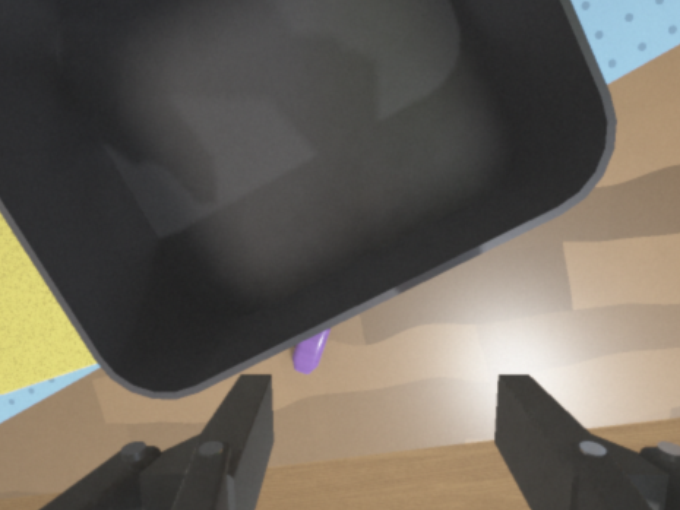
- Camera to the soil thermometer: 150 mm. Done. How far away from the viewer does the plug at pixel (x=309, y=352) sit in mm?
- About 246 mm
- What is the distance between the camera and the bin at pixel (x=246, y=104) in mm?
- About 229 mm
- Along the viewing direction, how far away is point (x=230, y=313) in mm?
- About 250 mm
